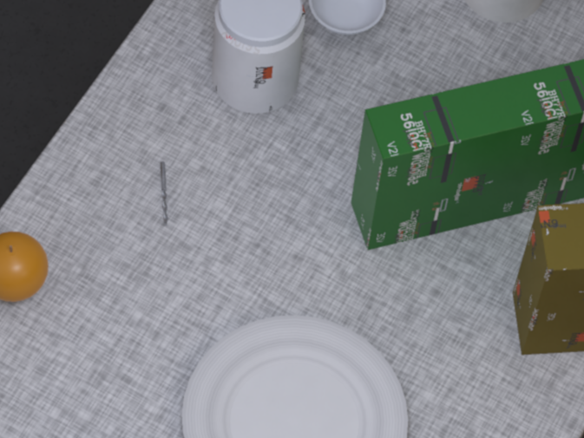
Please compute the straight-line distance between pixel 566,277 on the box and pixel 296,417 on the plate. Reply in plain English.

The 3D distance between pixel 566,277 on the box and pixel 296,417 on the plate comes to 30cm.

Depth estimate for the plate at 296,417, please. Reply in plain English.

Relative to the camera, the plate at 296,417 sits at a depth of 236cm.

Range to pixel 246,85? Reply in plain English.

In camera coordinates, pixel 246,85 has a depth of 247cm.

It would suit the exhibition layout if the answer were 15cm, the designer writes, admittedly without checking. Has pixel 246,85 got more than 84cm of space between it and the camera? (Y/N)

Y

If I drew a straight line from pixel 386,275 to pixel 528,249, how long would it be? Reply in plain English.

The Euclidean distance from pixel 386,275 to pixel 528,249 measures 17cm.

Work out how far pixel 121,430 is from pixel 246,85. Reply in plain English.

As the crow flies, pixel 121,430 to pixel 246,85 is 38cm.

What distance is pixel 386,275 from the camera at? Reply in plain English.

The distance between the lens and pixel 386,275 is 244cm.

